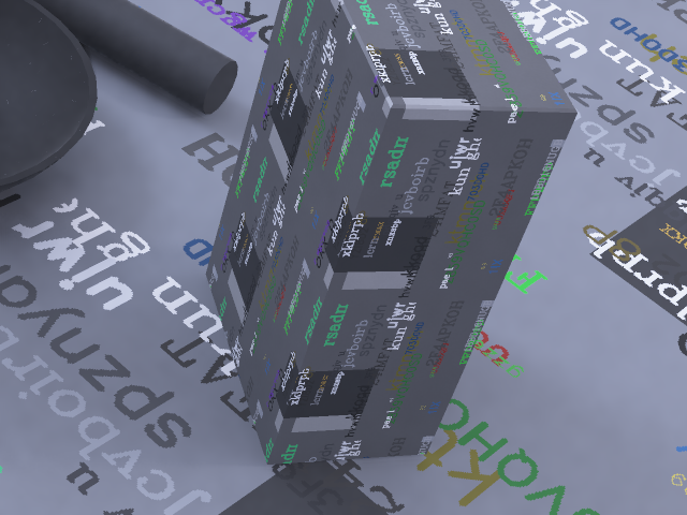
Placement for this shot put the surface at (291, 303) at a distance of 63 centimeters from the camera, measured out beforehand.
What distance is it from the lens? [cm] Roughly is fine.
63 centimeters
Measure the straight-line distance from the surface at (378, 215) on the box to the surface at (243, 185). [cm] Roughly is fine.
approximately 12 centimeters
